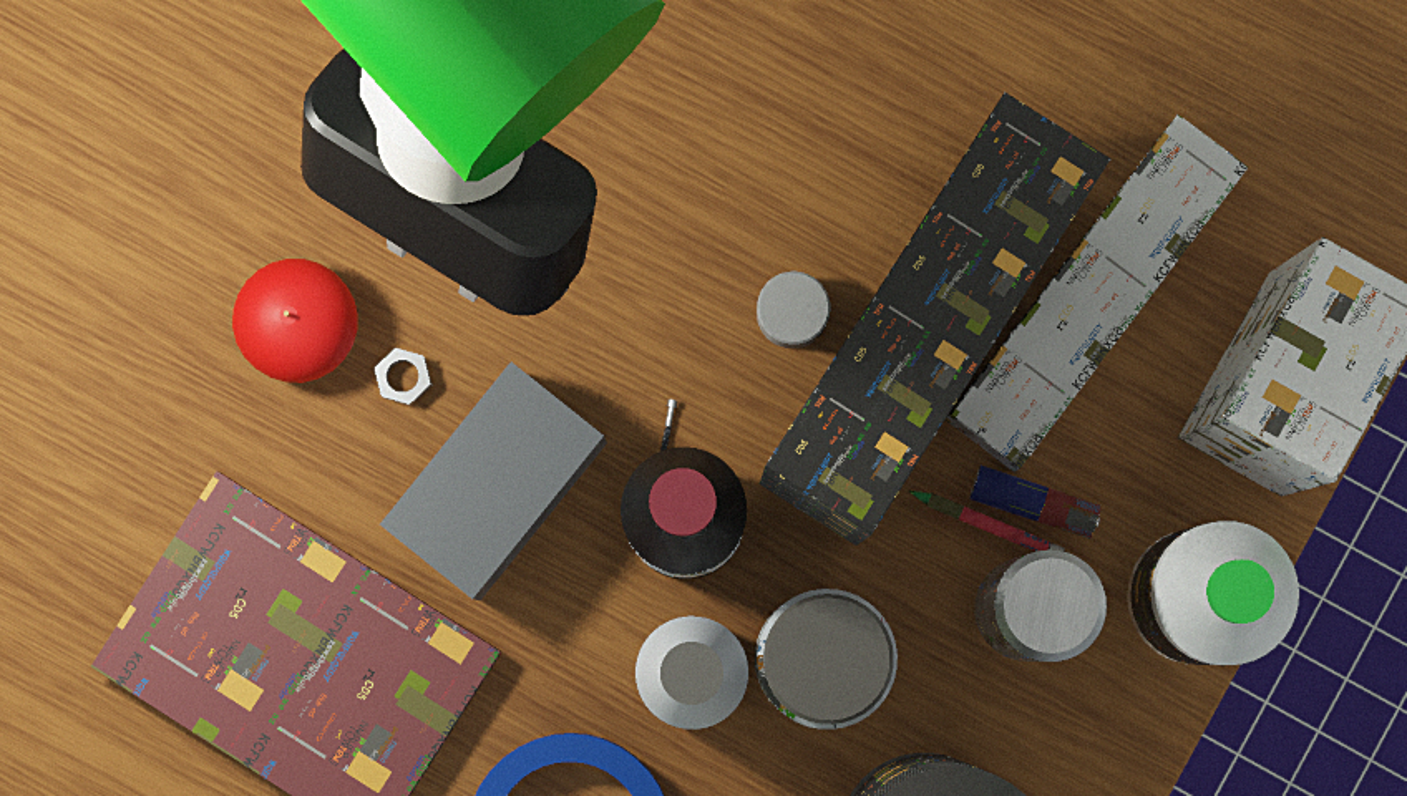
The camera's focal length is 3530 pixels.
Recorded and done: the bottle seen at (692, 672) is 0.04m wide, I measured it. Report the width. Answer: 0.04m
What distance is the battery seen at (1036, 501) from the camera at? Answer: 1.34m
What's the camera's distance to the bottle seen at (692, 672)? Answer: 1.25m
